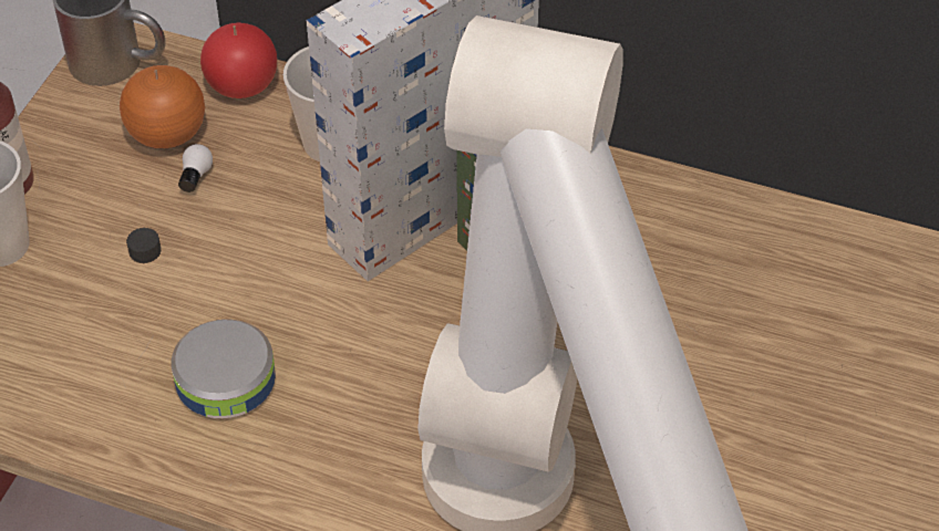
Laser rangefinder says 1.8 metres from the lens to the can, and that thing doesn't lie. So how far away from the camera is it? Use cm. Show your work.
Distance = 180.0 cm (from the question)
So the depth is 180.0 cm.
